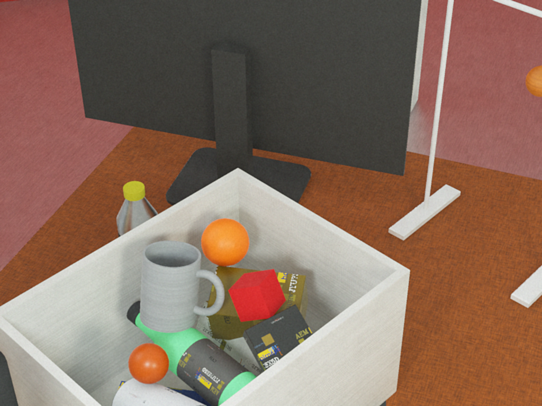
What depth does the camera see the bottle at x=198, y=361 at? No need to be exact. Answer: The camera is 1.15 m from the bottle at x=198, y=361.
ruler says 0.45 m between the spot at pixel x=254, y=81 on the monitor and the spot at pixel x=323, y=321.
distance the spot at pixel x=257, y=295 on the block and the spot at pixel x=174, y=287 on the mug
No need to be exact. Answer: 0.11 m
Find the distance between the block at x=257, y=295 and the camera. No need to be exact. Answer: It's 1.26 m away.
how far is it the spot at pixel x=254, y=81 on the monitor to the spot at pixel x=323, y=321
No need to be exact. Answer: Based on your figure, 0.45 m.
